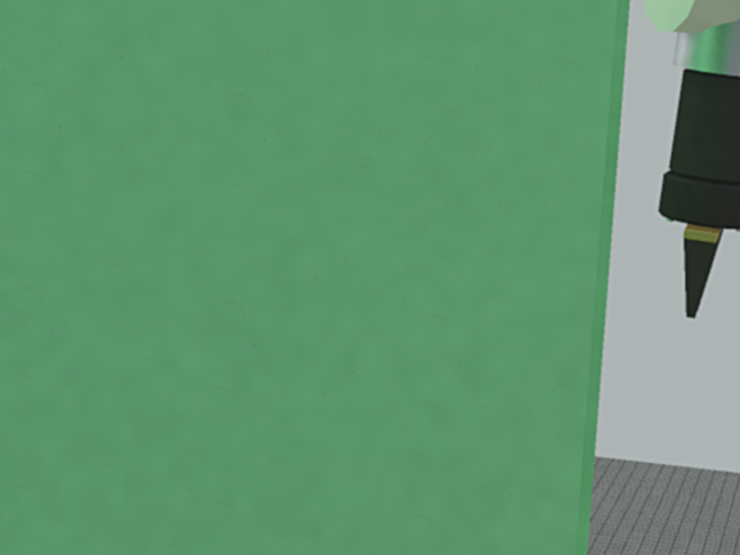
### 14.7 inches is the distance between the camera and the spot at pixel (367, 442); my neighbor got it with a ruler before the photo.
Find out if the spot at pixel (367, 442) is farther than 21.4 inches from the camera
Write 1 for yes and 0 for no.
0

